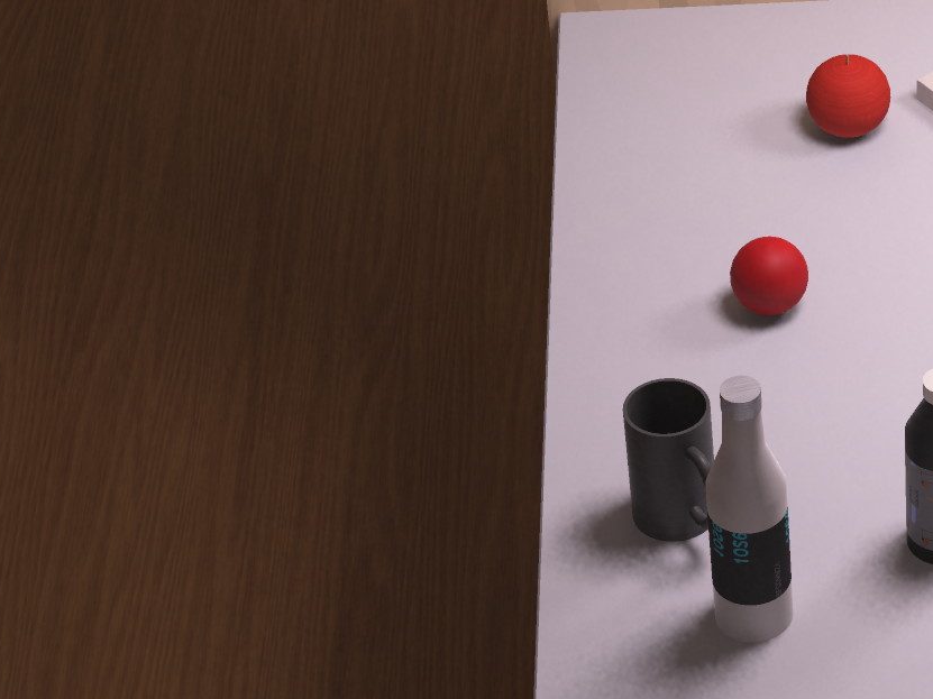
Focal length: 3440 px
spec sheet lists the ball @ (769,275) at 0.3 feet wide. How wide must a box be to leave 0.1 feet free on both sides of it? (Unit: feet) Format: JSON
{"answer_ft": 0.5}
